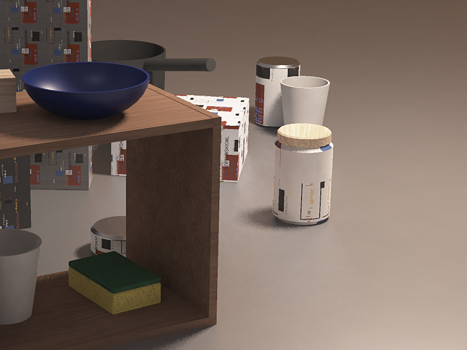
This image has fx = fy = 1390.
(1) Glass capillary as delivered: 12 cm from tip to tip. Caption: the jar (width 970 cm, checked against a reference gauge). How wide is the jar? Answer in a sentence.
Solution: That 970 cm doesn't fit this picture. I'd estimate 8 cm.
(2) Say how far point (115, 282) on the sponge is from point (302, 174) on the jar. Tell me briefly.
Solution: 40 cm or so.
